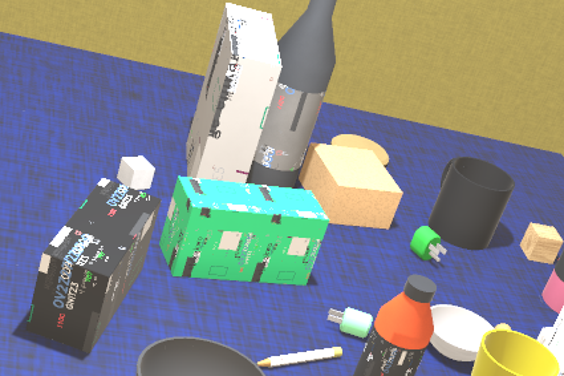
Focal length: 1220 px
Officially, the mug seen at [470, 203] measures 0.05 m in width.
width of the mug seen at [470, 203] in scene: 0.05 m
